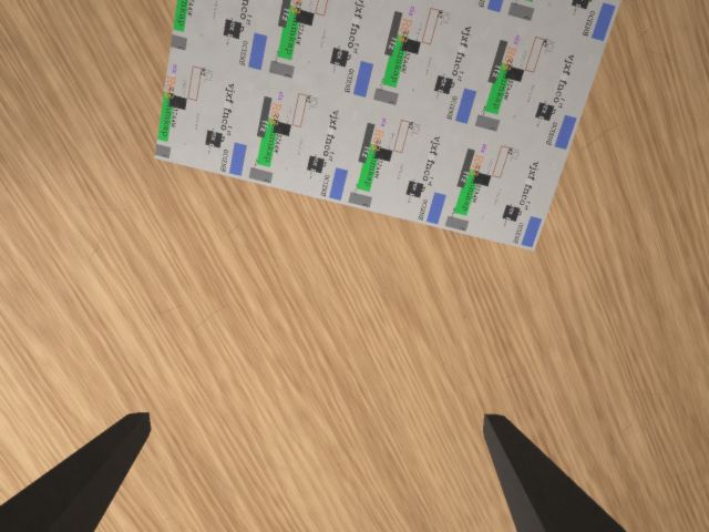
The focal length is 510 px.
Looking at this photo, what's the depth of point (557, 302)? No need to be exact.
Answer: The camera is separated from point (557, 302) by 0.41 m.
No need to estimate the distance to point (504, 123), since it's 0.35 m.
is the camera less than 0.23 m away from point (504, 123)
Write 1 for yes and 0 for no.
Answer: 0
